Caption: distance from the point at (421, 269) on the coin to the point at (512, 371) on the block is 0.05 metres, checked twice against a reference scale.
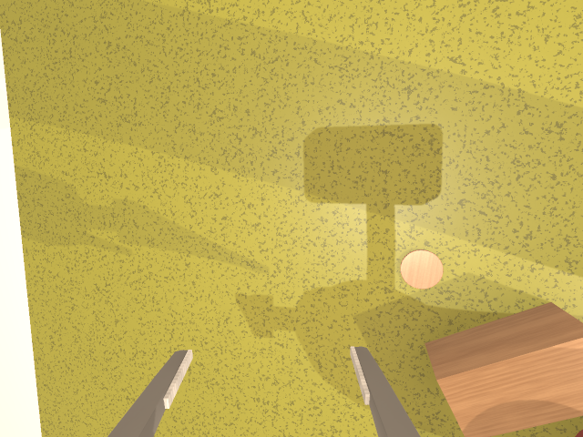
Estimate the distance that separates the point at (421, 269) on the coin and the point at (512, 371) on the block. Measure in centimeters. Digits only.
5

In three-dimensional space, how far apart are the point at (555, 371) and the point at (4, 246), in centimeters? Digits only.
134.9

